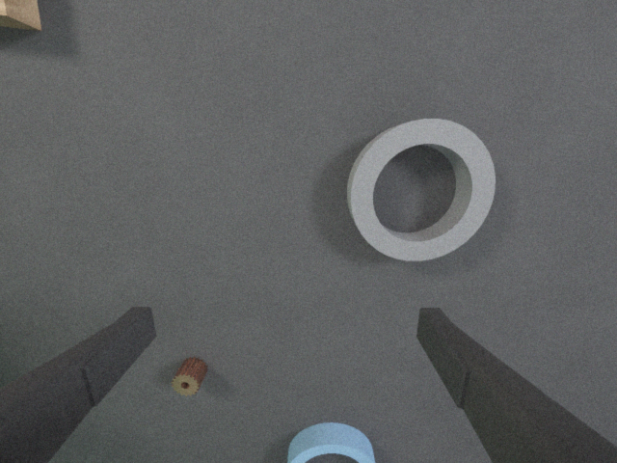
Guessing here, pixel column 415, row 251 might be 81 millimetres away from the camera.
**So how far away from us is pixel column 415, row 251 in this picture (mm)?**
221

